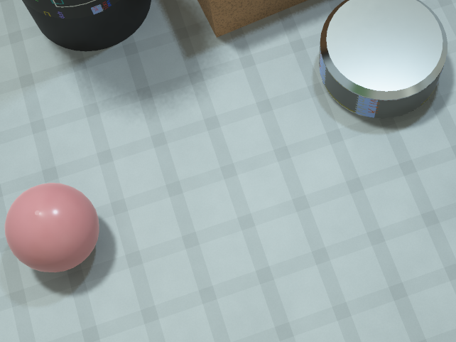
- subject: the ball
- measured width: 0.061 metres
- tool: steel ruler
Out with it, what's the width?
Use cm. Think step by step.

True size ≈ 6.1 cm, as given
There's nothing to calculate: the width is 6.1 cm.
